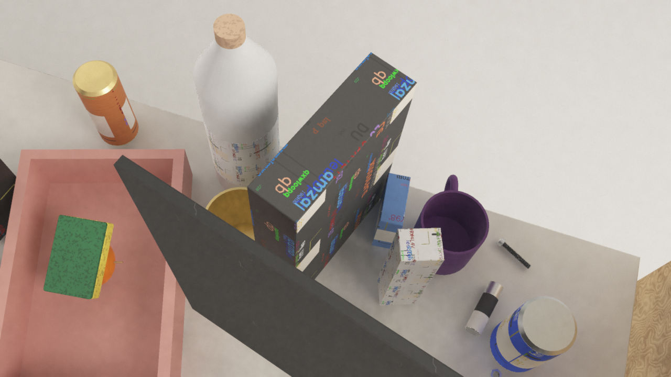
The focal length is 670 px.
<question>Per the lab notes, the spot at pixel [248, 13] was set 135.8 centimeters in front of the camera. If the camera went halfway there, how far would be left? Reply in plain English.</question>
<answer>Going by the figure you gave, it's 67.9 centimeters.</answer>
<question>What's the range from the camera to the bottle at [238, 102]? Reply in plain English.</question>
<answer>The bottle at [238, 102] has a depth from the camera of 51.1 centimeters.</answer>
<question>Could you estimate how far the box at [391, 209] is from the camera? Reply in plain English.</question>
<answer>Relative to the camera, the box at [391, 209] sits at a depth of 60.4 centimeters.</answer>
